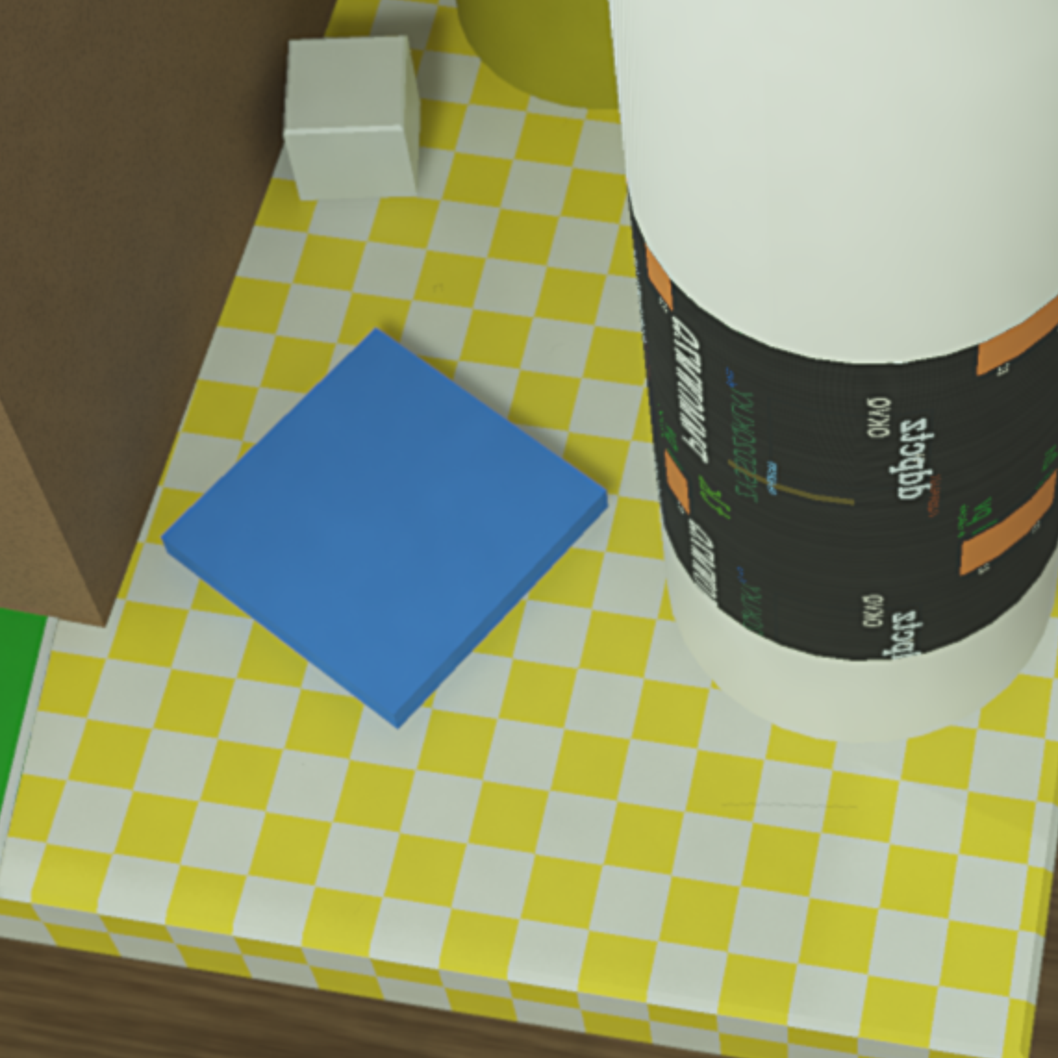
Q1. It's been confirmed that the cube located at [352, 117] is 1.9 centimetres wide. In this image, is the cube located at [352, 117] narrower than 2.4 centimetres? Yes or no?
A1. Yes.

